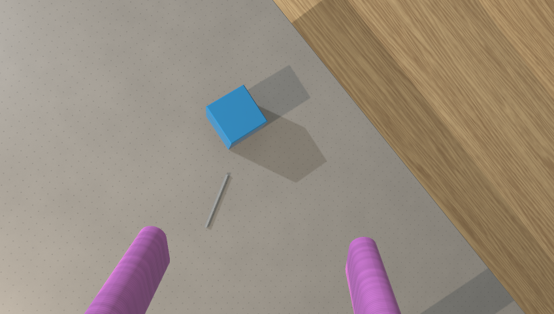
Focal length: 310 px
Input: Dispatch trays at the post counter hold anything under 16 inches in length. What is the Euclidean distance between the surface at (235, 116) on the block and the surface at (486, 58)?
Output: The vector from the surface at (235, 116) on the block to the surface at (486, 58) has a length of 64.5 inches.
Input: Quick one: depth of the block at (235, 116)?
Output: The camera sees the block at (235, 116) at a depth of 15.1 inches.
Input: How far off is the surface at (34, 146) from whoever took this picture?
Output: The camera is separated from the surface at (34, 146) by 15.1 inches.
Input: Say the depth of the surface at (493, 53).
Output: Seen from the camera, the surface at (493, 53) lies at a depth of 60.8 inches.
